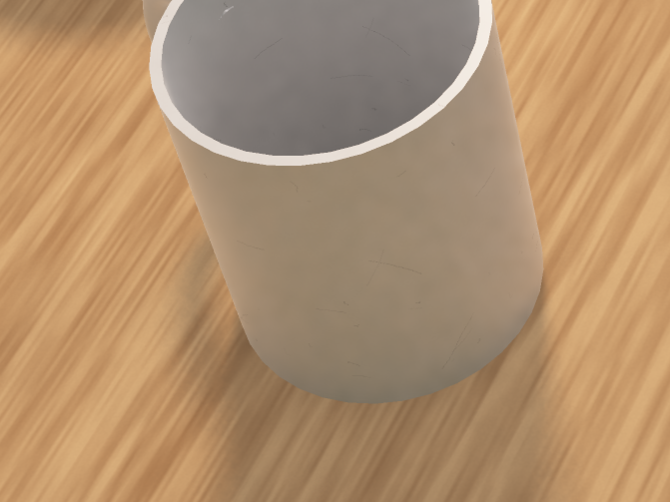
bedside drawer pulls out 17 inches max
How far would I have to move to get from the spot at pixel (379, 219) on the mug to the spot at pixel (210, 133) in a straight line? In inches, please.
about 2.9 inches
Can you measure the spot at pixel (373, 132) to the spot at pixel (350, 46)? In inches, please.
about 1.4 inches
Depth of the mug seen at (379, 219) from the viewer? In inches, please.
about 20.6 inches
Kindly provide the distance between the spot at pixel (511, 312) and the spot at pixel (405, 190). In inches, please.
about 2.8 inches
